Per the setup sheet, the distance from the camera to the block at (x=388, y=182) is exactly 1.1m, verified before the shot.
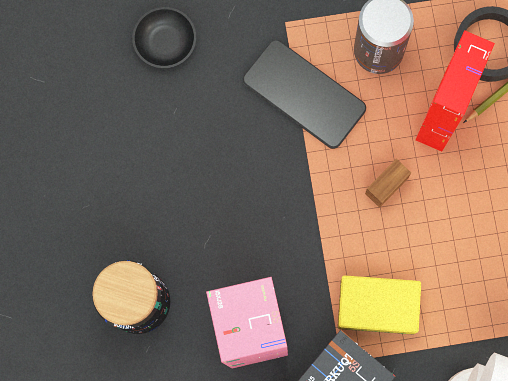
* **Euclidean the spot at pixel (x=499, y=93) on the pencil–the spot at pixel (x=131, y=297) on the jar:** 0.43m.
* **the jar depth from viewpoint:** 1m.
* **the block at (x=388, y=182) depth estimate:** 1.1m.
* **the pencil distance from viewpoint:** 1.14m.
